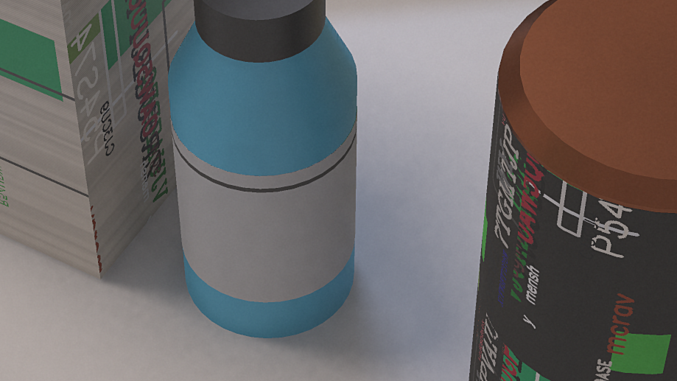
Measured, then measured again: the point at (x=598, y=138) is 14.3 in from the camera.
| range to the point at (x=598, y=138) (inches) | 14.3 |
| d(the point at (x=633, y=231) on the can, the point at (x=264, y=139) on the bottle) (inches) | 4 |
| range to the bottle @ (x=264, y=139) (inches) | 16.9 |
